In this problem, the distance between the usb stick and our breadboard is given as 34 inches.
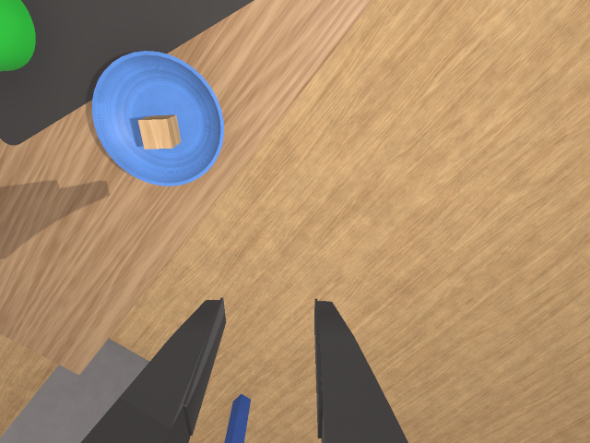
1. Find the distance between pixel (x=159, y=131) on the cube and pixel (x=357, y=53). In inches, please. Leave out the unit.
37.1
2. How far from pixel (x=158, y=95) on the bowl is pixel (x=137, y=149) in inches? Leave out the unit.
2.2
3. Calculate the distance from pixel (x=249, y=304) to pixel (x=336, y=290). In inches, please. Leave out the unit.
14.5
